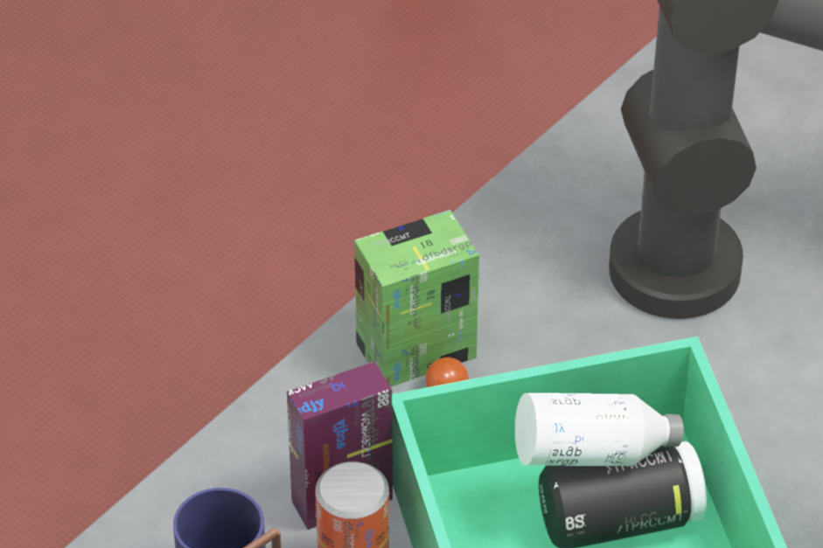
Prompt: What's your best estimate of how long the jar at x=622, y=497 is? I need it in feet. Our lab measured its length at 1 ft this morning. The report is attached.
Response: 1 ft.

